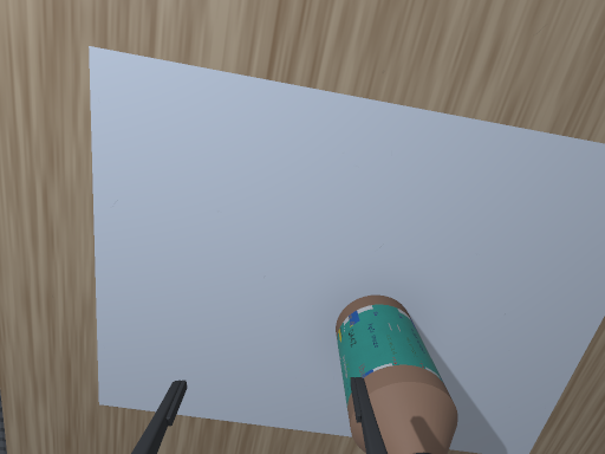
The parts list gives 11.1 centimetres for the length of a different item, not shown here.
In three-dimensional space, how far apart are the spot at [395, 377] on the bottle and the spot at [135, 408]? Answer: 26.8 centimetres
